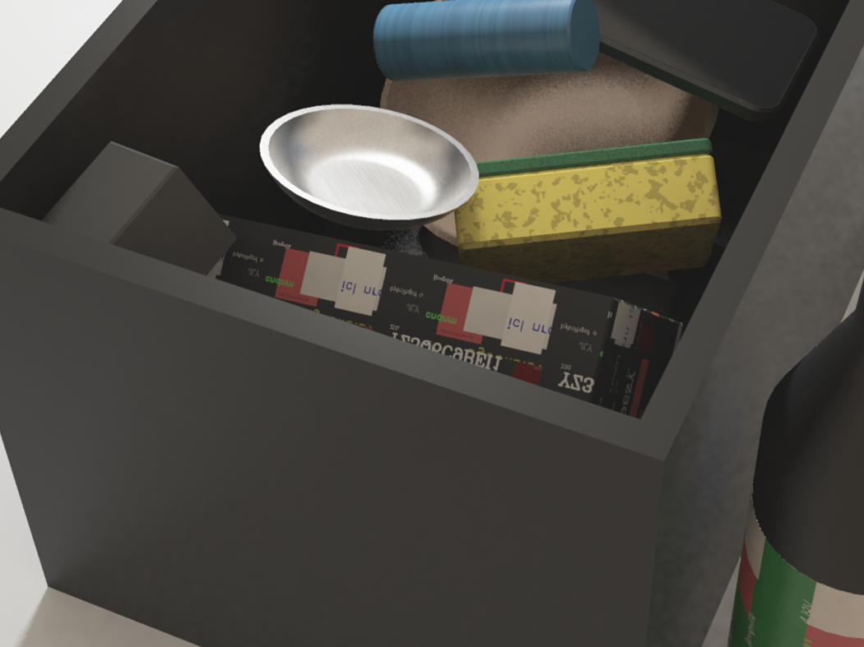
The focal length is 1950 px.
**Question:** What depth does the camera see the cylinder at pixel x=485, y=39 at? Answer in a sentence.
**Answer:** It's 78.6 cm away.

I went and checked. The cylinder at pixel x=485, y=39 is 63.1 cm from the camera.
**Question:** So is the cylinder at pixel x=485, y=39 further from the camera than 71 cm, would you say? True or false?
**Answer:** False

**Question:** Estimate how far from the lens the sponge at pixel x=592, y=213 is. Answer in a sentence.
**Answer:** The depth is 60 cm.

